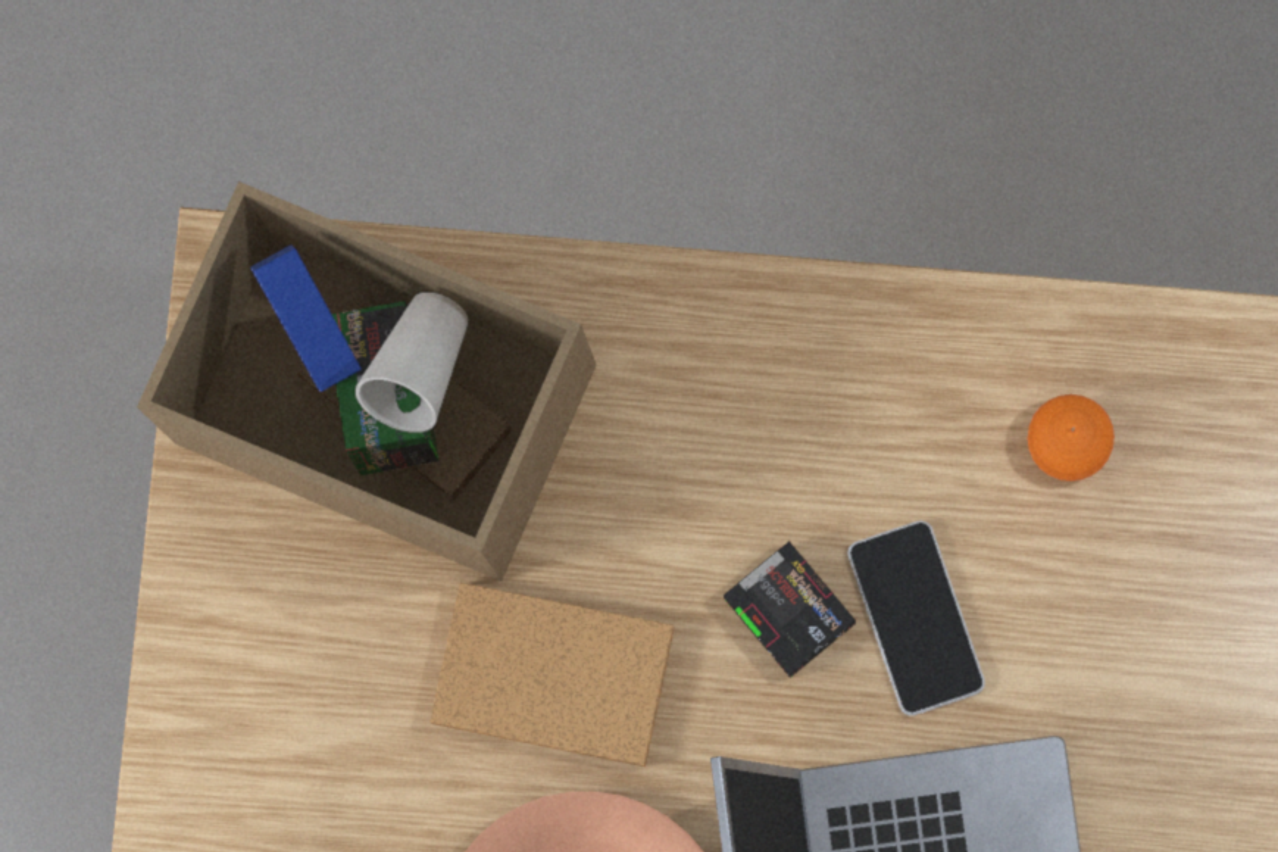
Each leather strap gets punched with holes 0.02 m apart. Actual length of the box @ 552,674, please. 0.18 m
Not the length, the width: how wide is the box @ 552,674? 0.12 m
